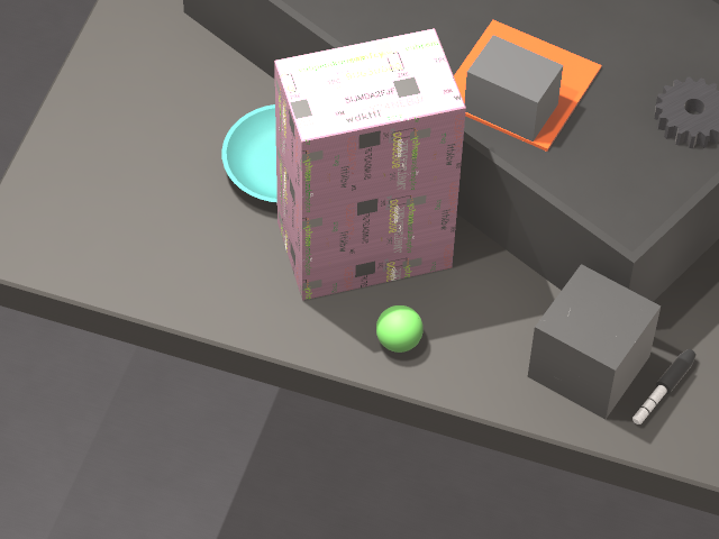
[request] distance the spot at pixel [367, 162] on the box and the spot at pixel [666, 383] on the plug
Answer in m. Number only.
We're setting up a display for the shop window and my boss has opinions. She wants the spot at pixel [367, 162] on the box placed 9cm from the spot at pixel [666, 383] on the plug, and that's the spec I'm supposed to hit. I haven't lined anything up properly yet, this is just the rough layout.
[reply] 0.23
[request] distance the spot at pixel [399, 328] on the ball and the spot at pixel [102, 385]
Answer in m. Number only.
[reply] 1.13
